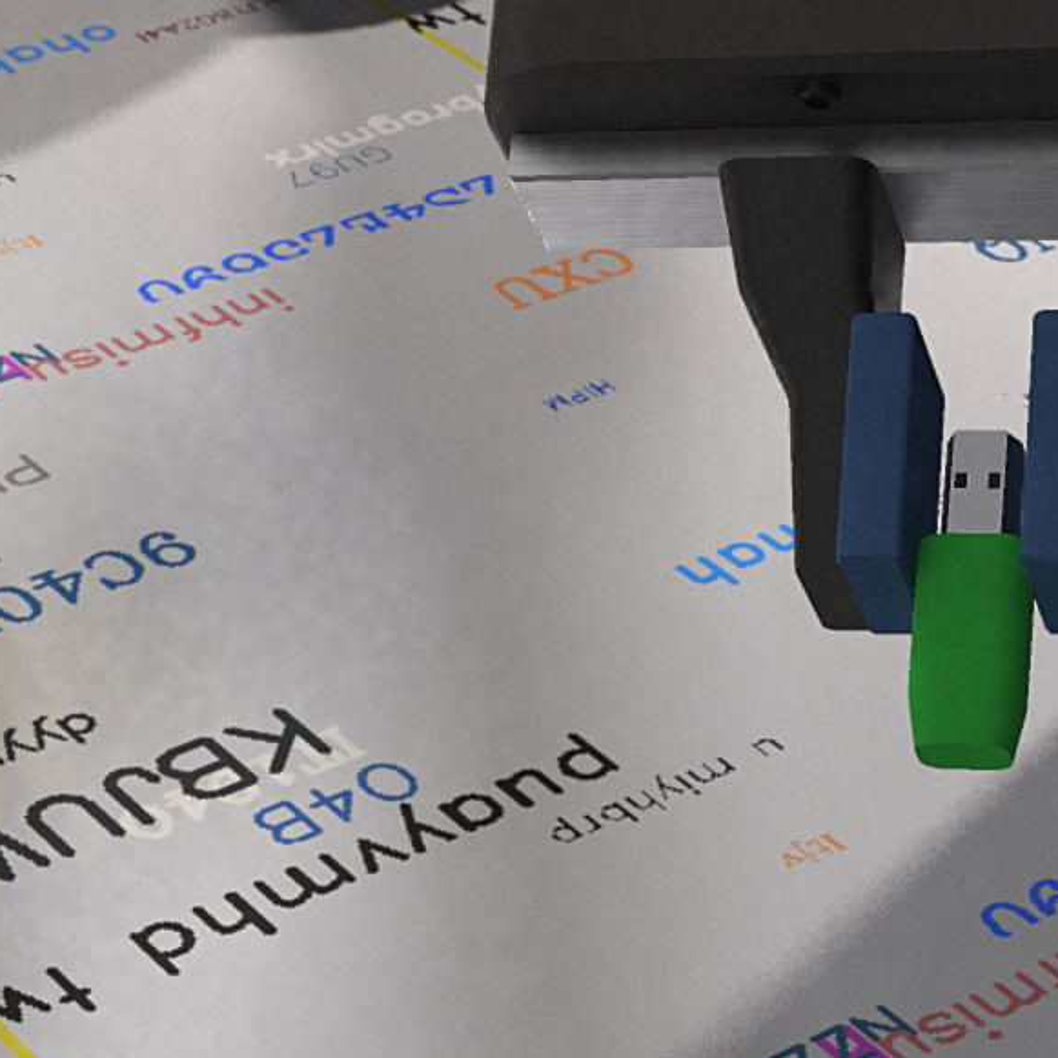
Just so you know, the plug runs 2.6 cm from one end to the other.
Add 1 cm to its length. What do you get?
3.6 cm

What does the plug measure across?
0.9 cm

